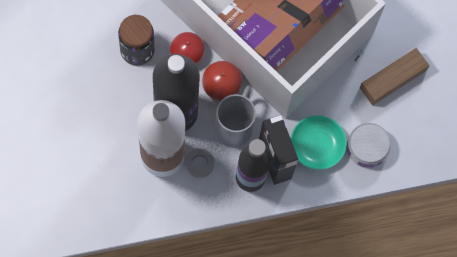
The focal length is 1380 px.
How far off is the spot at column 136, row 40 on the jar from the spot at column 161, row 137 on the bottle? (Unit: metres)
0.27 meters
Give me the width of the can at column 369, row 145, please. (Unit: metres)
0.08 meters
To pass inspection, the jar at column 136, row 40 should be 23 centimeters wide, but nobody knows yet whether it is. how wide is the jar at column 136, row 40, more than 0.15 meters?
no
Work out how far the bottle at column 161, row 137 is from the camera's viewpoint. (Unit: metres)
2.51 meters
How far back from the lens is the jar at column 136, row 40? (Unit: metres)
2.7 meters
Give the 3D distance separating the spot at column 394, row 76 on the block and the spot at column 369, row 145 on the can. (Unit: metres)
0.15 meters
